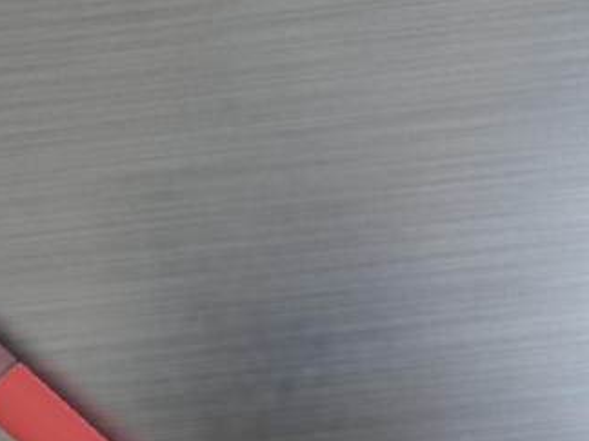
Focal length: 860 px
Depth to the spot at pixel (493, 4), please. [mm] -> 151 millimetres
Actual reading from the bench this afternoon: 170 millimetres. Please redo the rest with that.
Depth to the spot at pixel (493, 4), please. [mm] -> 170 millimetres
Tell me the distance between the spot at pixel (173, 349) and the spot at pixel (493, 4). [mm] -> 91 millimetres
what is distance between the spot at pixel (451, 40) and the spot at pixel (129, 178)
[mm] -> 68 millimetres
